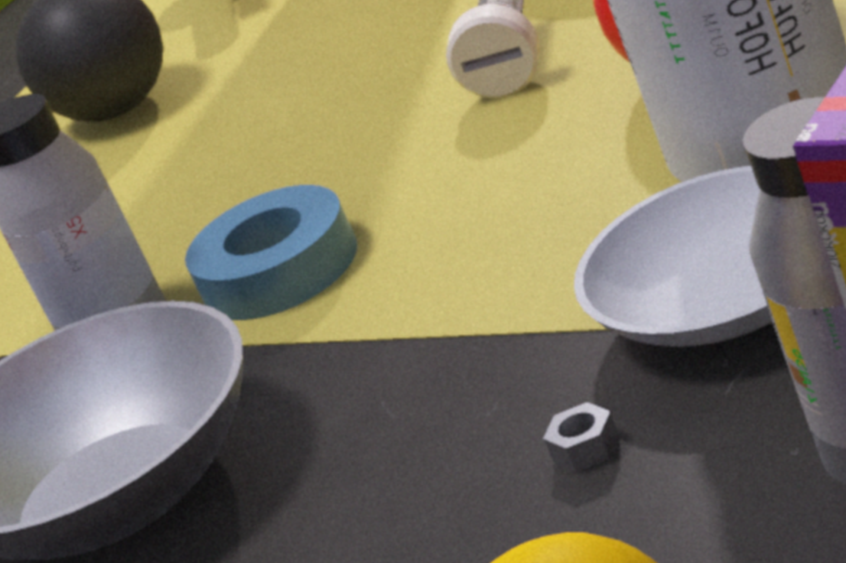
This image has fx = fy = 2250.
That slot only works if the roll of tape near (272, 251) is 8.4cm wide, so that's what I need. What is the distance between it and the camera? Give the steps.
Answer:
Physical size ≈ 6.2 cm
Endpoints: (197, 289), (346, 215)
Size in the image = √((346 - 197)² + (289 - 215)²) = 166 px
Distance from the camera = focal length × physical size / size in the image = 2250 × 6.2 / 166 = 84.0 cm
